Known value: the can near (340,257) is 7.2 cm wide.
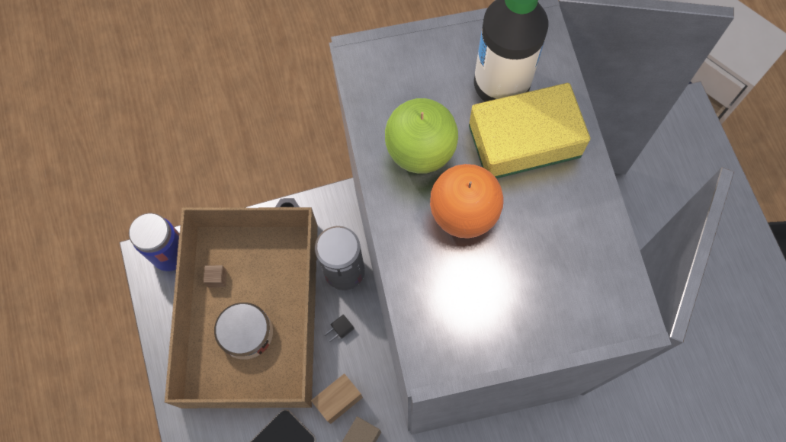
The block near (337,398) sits 119 cm from the camera.
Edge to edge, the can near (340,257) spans 7.2 cm.
